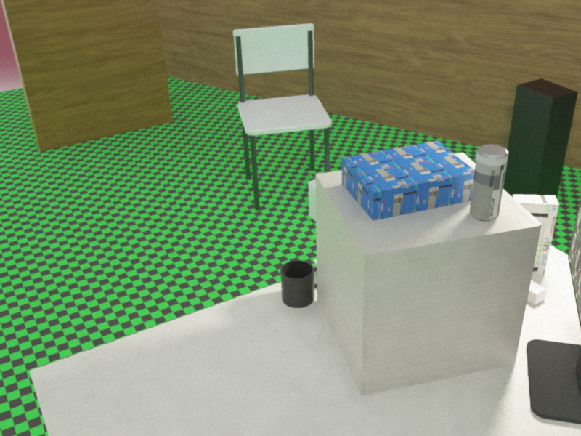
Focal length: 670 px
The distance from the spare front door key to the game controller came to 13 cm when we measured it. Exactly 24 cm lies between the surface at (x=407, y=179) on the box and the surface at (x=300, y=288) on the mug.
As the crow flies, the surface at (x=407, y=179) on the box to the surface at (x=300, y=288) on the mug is 24 cm.
